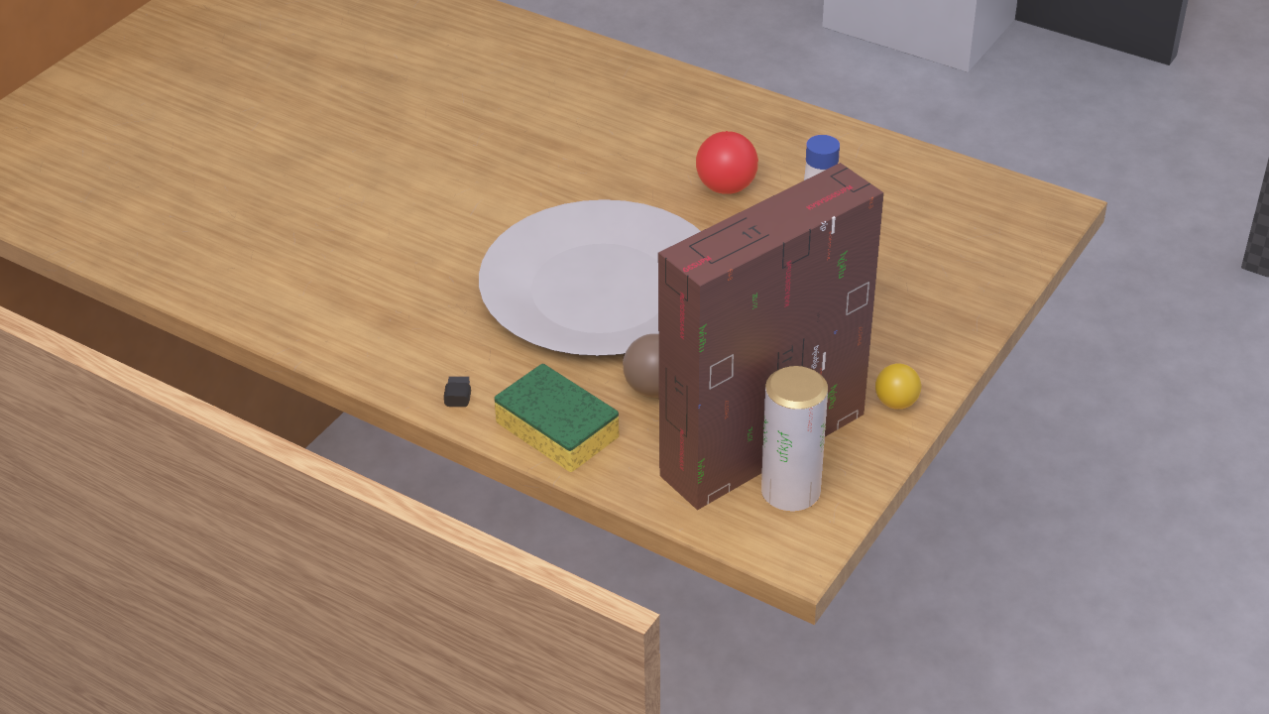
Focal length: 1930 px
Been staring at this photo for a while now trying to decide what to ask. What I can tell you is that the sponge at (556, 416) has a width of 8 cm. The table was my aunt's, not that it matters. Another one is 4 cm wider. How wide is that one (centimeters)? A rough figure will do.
It works out to 12 cm.

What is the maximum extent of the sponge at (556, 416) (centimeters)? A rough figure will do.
It's 12 cm long.

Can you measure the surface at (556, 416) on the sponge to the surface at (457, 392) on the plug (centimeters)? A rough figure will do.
Straight line: 12 cm.

